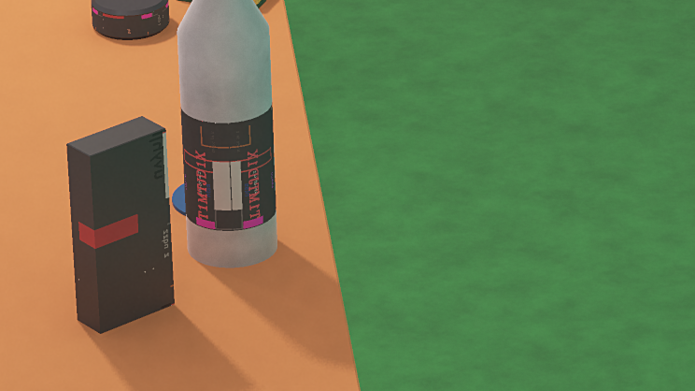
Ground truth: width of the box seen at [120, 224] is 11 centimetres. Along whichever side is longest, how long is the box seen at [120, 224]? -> About 22 centimetres.
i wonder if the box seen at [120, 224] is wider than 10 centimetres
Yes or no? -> Yes.
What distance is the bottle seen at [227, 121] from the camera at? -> About 434 centimetres.
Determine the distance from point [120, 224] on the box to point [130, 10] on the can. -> About 74 centimetres.
